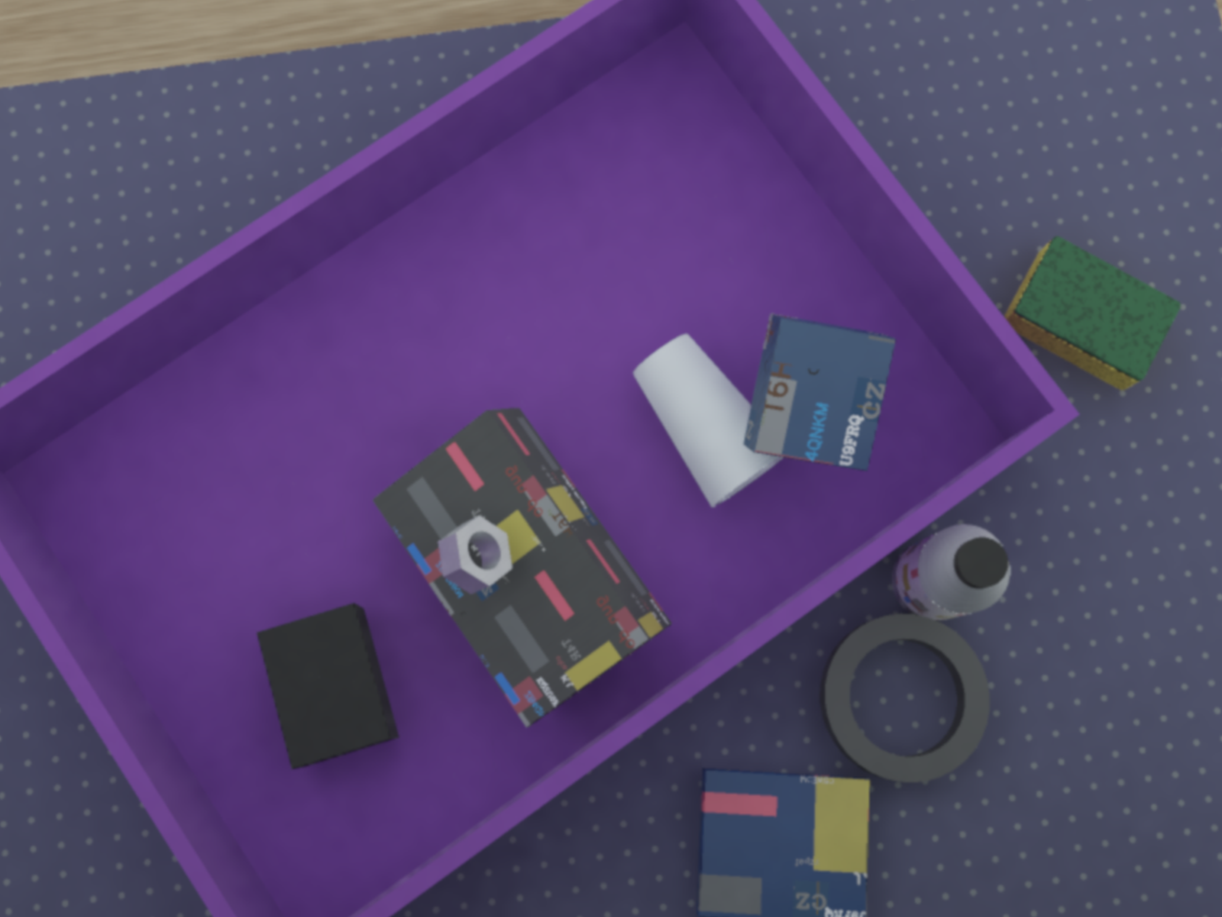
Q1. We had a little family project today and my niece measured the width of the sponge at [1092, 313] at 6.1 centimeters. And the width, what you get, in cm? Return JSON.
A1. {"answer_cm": 6.1}

